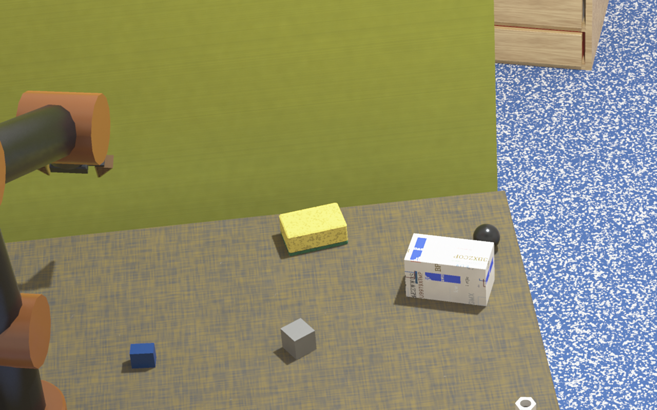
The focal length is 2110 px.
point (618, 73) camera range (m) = 4.95
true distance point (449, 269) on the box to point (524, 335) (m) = 0.15
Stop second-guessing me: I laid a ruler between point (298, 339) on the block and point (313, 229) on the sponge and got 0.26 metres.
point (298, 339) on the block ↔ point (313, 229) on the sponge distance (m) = 0.26
